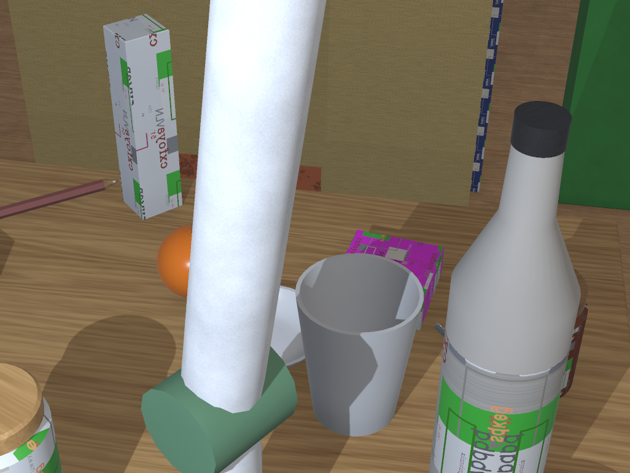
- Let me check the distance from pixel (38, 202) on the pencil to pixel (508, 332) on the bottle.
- 21.6 inches
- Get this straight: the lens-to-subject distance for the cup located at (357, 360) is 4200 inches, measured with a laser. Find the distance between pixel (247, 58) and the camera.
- 16.1 inches
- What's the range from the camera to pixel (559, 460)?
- 30.1 inches
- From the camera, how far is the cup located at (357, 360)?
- That 4200 inches doesn't fit this picture. I'd estimate 28.4 inches.
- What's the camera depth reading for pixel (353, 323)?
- 31.6 inches
